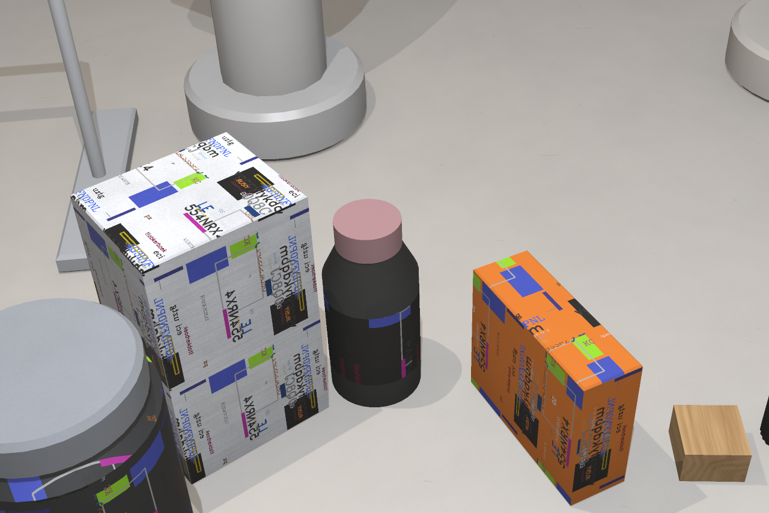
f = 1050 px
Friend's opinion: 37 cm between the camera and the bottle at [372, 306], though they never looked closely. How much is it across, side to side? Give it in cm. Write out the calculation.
Distance from the camera ~ 47.5 cm
Edges: (324, 304), (419, 301)
Size in pixels = sqrt((419 - 324)**2 + (304 - 301)**2) = 95 px
Actual size = distance from the camera * size in pixels / focal length = 47.5 * 95 / 1050 = 4.3 cm
